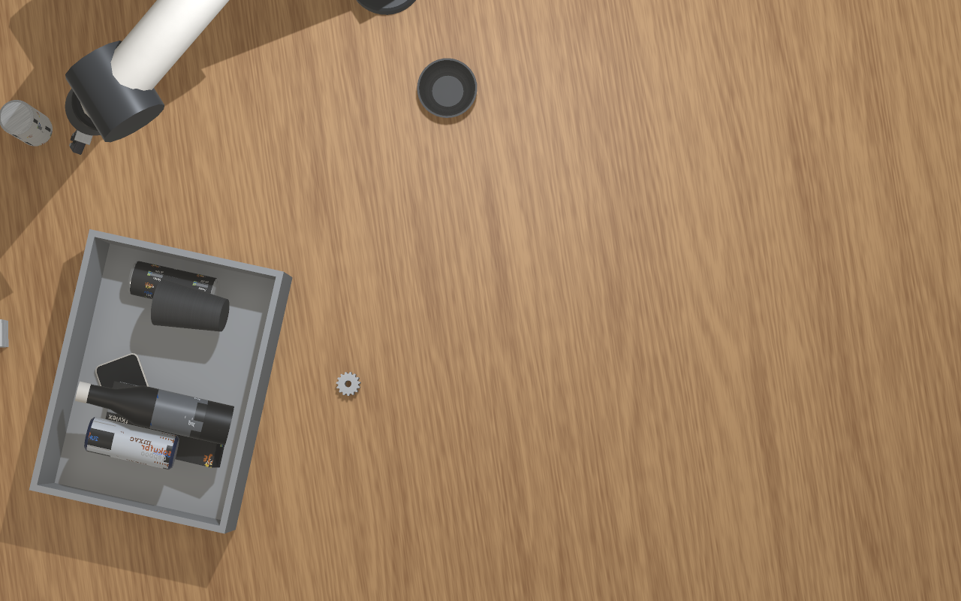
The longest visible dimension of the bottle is 0.23 m.
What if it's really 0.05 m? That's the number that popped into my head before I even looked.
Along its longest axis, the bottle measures 0.23 m.
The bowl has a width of 0.09 m.
